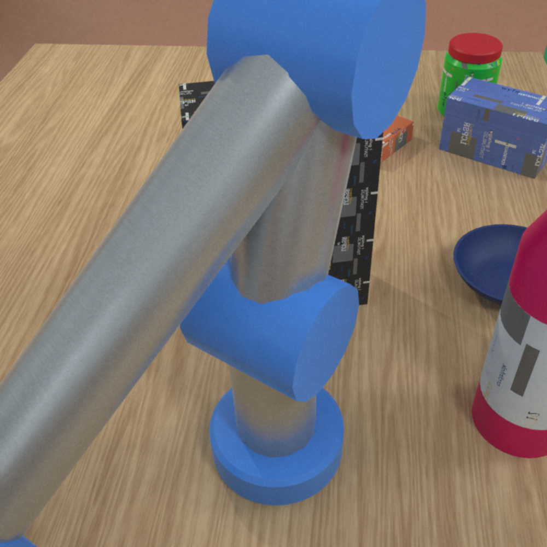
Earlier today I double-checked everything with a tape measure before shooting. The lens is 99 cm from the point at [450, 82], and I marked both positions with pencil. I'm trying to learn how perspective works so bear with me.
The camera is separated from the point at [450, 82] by 99 cm.
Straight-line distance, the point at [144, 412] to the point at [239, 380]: 18 cm.
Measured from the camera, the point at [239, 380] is 50.2 cm away.
